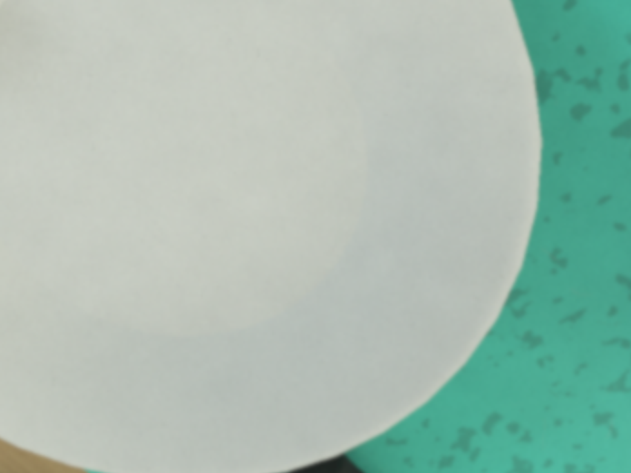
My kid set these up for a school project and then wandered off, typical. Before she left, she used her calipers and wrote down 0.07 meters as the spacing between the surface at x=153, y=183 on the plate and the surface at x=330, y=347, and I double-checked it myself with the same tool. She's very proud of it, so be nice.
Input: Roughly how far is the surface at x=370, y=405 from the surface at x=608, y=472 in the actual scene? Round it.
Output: 0.1 meters
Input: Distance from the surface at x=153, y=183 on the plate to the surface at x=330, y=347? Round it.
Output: 0.07 meters
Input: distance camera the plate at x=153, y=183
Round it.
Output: 0.21 meters
